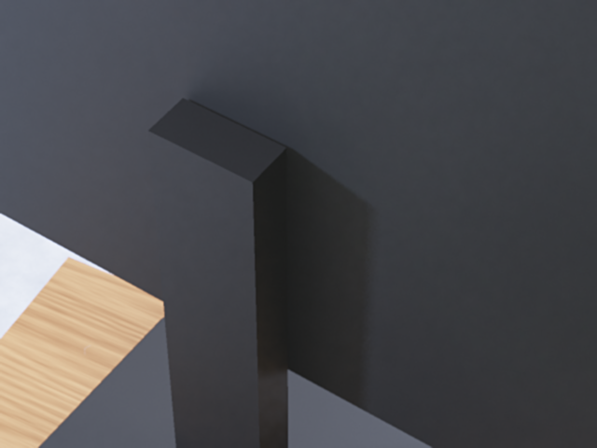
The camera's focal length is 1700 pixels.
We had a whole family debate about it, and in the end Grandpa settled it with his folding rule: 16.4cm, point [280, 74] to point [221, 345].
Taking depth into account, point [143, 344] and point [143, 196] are 19.9cm apart.
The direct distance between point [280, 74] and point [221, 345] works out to 16.4cm.
